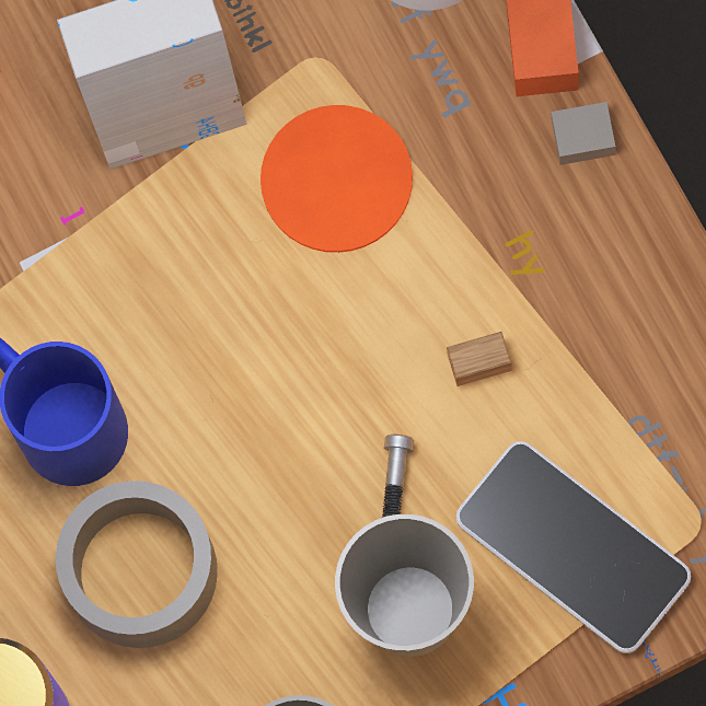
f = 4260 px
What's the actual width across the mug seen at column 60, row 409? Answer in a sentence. It's about 0.07 metres across.
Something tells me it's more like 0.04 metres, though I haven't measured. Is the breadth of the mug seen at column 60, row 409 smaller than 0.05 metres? No.
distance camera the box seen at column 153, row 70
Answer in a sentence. Its depth is about 2.61 metres.
